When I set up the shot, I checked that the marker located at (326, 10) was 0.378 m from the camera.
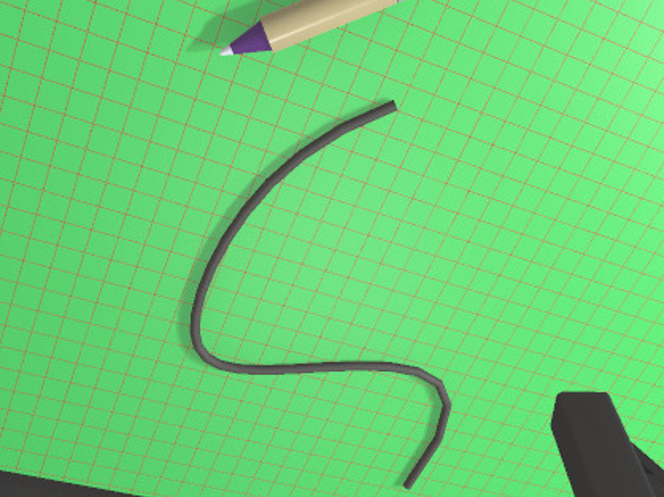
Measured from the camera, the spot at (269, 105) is 0.415 m away.
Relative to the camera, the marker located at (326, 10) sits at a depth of 0.378 m.
